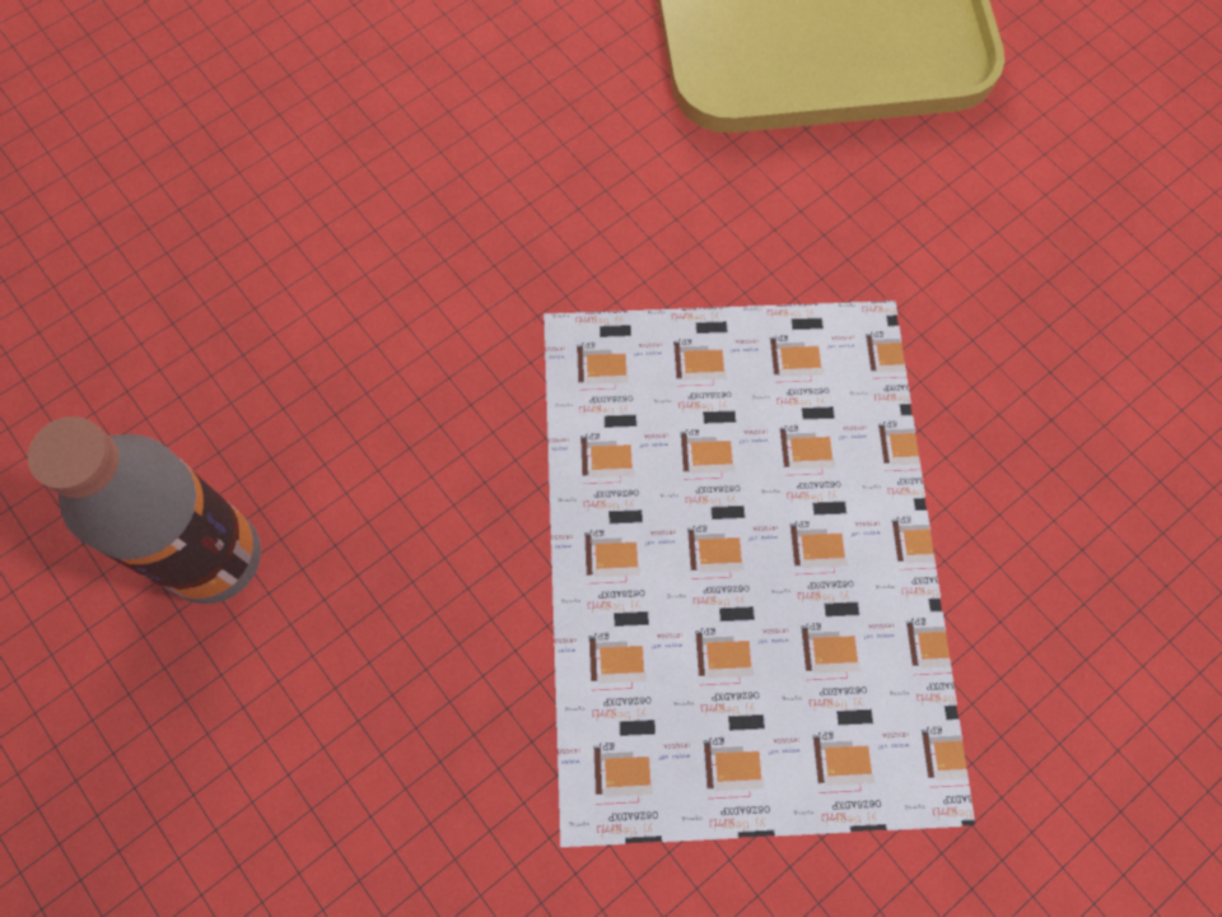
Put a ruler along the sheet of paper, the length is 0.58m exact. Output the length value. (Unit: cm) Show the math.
Real span = 58.0 cm (given)
Answer: 58.0 cm
